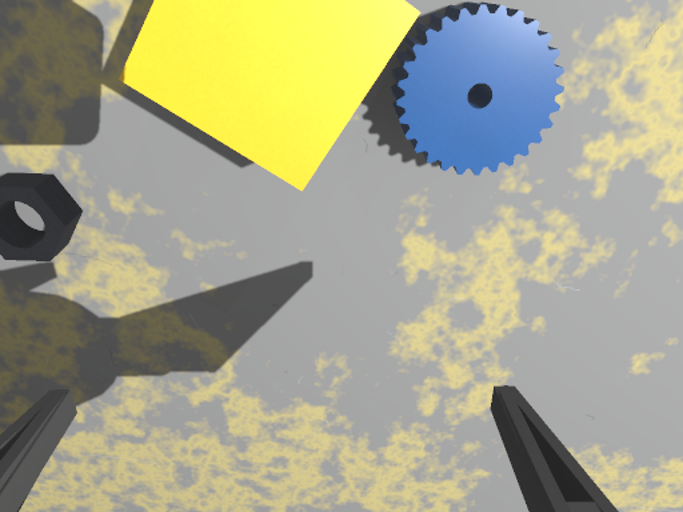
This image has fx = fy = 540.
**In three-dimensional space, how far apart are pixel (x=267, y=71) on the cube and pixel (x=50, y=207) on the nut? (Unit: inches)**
3.7 in

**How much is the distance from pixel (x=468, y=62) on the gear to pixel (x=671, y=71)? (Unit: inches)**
2.7 in

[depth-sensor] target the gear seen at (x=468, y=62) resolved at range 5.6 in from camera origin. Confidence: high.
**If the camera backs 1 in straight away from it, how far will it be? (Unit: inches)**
6.6 in

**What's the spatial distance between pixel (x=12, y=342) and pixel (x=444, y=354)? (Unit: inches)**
6.7 in

